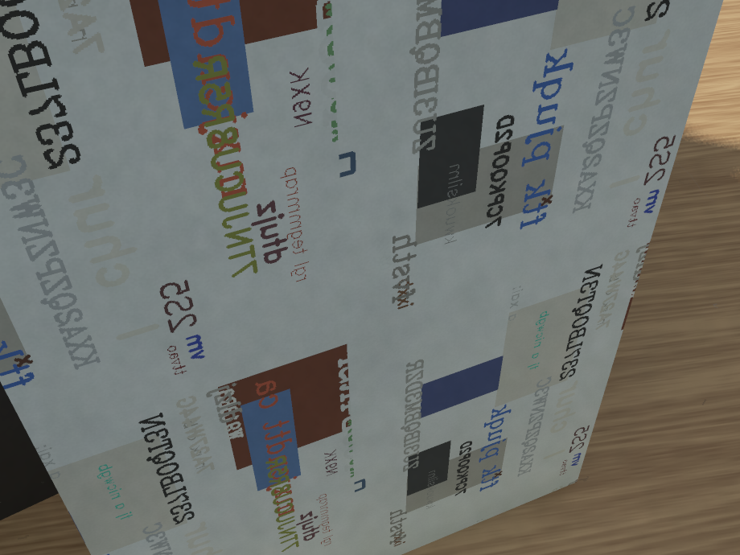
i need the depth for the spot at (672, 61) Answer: 22 cm.
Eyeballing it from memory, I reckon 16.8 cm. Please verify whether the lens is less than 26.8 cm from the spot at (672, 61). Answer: Yes.
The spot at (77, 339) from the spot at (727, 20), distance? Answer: 62.5 cm.
